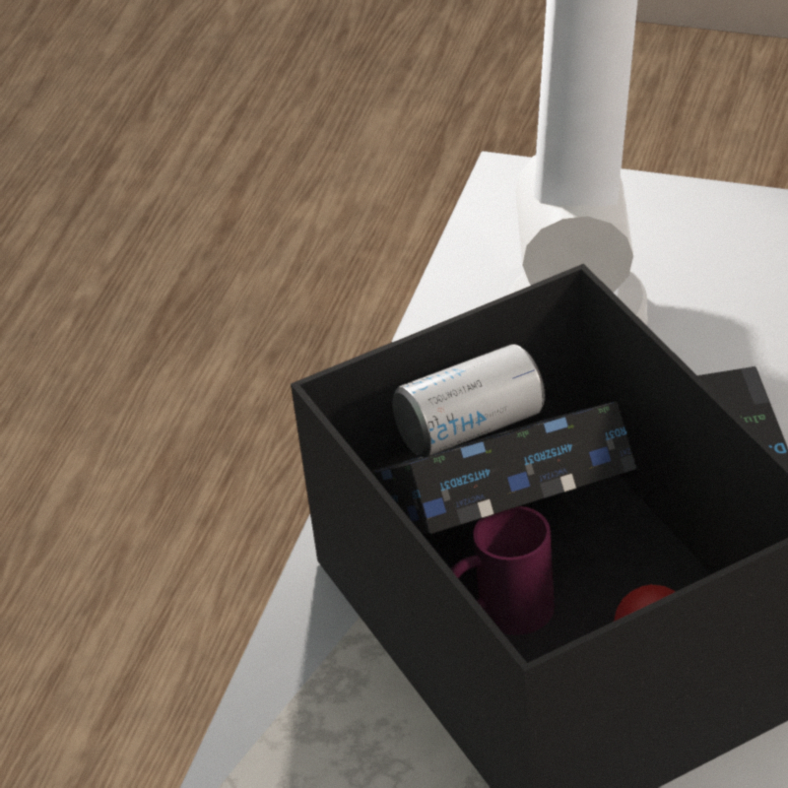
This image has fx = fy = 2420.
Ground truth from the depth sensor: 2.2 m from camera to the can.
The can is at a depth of 2.2 m.
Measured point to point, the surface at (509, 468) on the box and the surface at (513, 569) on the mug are 0.1 m apart.
